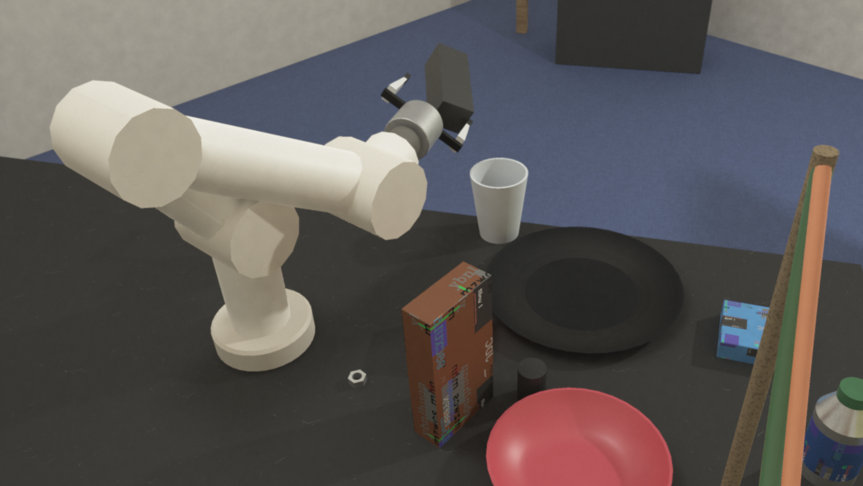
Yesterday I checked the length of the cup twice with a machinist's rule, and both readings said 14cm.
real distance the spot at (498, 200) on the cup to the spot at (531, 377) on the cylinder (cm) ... 34.8
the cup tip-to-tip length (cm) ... 14
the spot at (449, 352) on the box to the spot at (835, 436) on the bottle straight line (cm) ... 42.7
